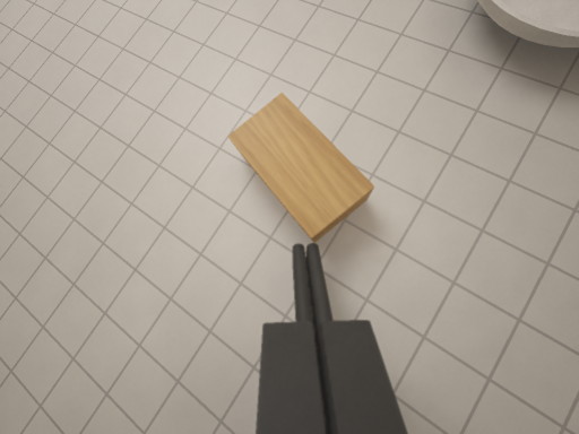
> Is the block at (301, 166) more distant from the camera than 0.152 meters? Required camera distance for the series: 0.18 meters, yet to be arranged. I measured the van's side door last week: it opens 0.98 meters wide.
nope
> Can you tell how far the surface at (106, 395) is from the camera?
approximately 0.128 meters
